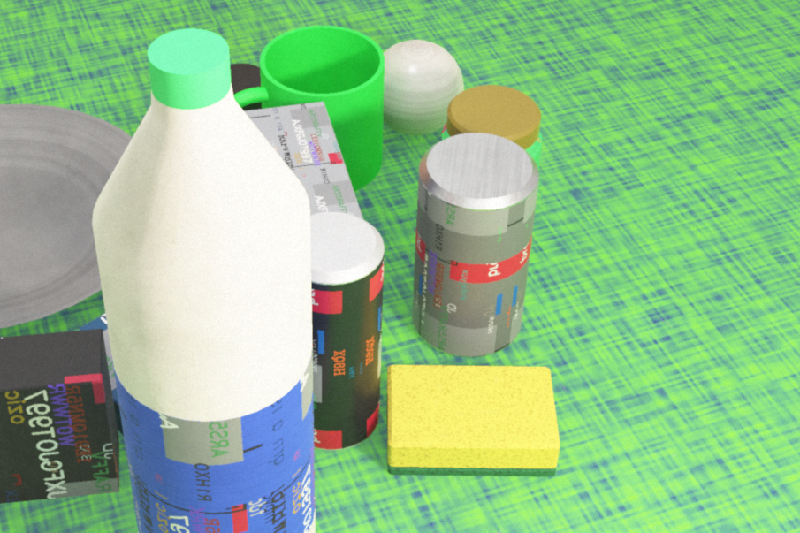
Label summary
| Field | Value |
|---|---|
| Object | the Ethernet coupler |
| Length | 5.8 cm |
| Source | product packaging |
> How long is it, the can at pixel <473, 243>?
13.2 cm
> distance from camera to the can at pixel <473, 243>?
76.3 cm
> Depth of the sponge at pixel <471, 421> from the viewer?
75.5 cm
